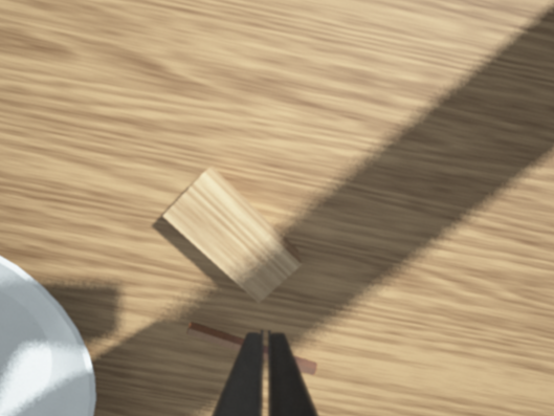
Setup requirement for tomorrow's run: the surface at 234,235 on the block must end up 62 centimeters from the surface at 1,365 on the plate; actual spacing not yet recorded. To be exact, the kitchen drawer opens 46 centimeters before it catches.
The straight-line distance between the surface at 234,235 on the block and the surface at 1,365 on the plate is 16 centimeters.
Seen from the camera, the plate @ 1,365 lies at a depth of 19 centimeters.
